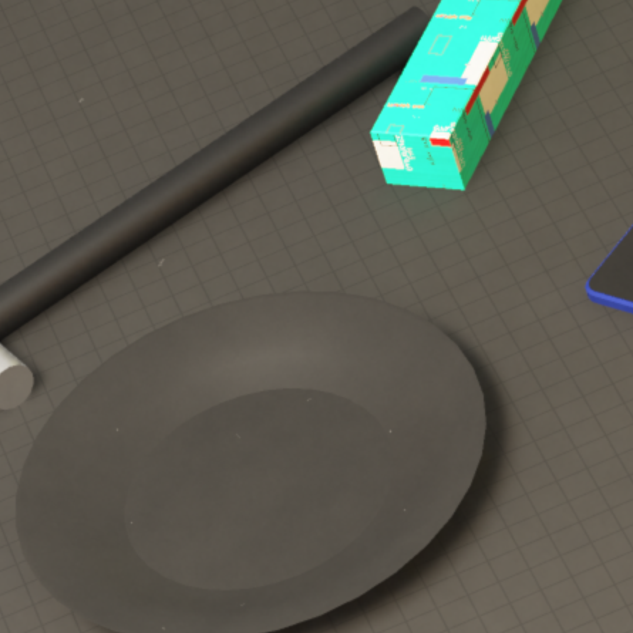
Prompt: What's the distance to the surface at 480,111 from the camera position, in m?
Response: About 2.55 m.

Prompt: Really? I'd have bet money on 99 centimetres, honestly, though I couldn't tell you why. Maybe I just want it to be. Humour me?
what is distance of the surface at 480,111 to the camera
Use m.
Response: About 2.55 m.

